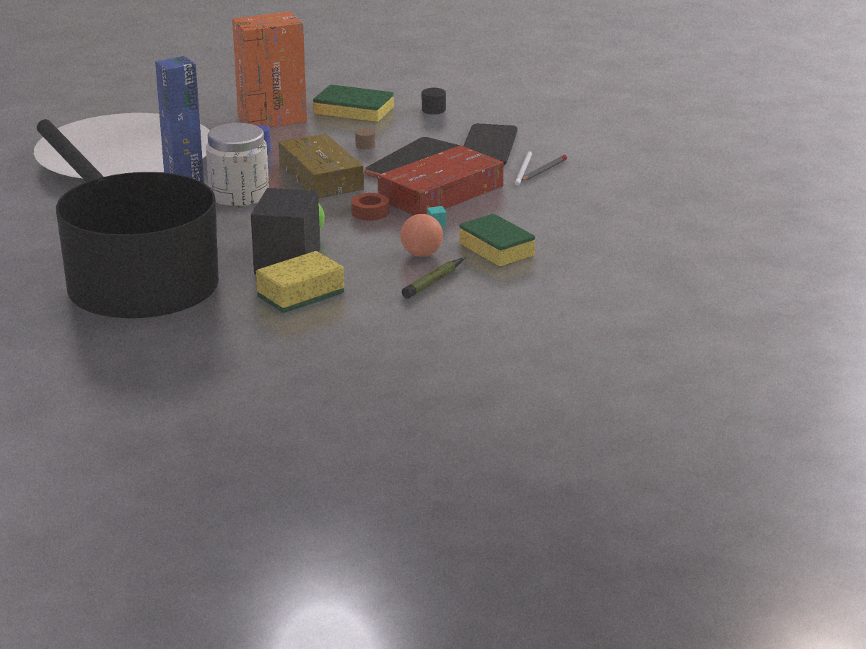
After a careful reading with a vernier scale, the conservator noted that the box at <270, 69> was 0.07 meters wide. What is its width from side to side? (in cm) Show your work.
Actual size = 7.0 cm (as stated)
So the width is 7.0 cm.
